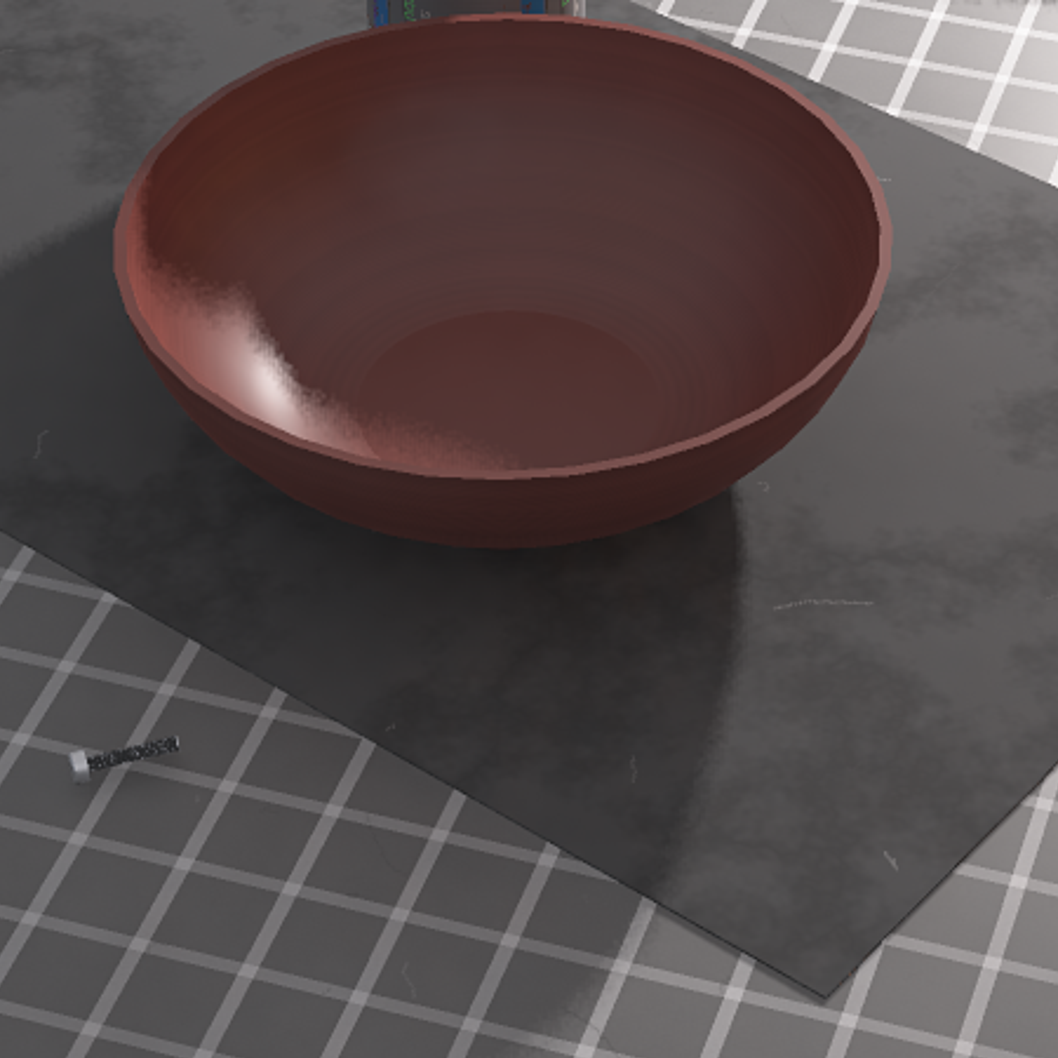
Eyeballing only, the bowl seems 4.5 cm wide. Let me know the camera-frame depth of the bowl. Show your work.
Real span ≈ 18.6 cm
Edge pixels: (116, 262), (877, 298)
Span in the image = √((877 − 116)² + (298 − 262)²) = 762 px
Focal length ≈ 3790 px
Distance = focal length × real span ÷ span in the image = 3790 × 18.6 ÷ 762 = 92.5 cm
